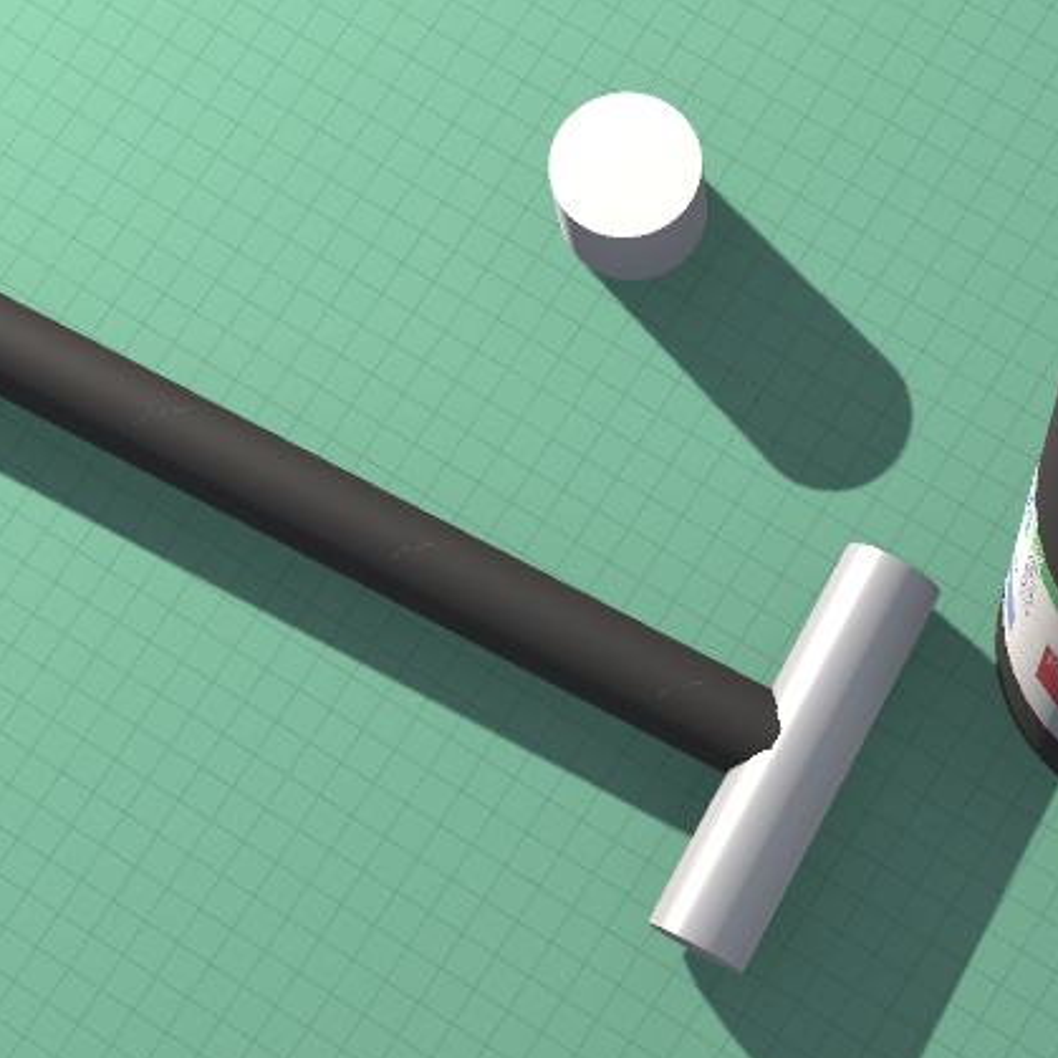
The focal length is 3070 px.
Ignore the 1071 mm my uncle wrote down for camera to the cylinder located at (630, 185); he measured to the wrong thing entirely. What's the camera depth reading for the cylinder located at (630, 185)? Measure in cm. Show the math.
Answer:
Actual size ≈ 3.9 cm
Edges: (555, 204), (700, 168)
Size in pixels = √((700 - 555)² + (204 - 168)²) = 149 px
Depth = focal length × actual size / size in pixels = 3070 × 3.9 / 149 = 80.4 cm
